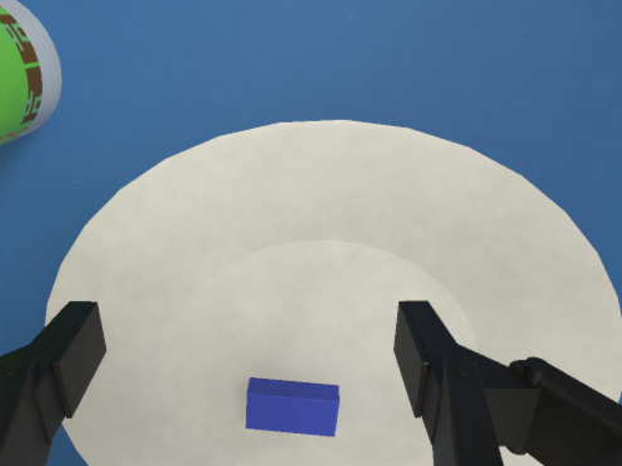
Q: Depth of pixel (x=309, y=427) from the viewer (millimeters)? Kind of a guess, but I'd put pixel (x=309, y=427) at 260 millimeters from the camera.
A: Approx. 241 millimeters
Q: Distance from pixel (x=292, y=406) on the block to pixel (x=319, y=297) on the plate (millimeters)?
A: Approx. 58 millimeters
